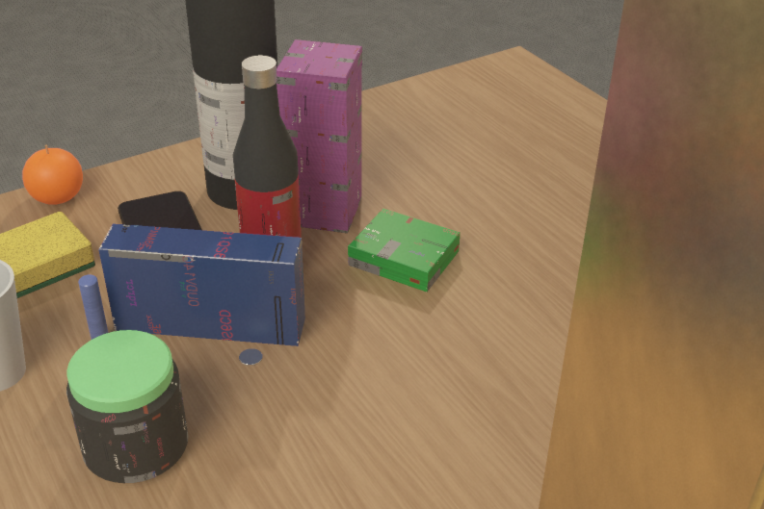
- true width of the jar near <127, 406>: 83mm.
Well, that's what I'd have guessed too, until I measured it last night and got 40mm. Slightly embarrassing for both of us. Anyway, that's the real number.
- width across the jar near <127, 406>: 40mm.
